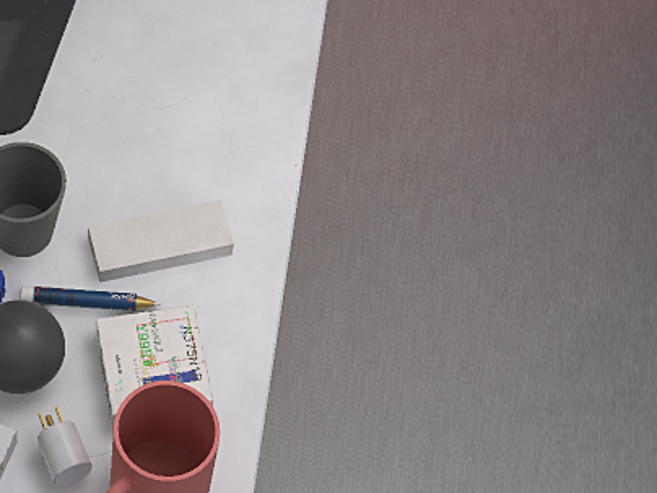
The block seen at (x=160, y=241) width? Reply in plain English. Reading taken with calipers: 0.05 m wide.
0.05 m, as you mentioned.
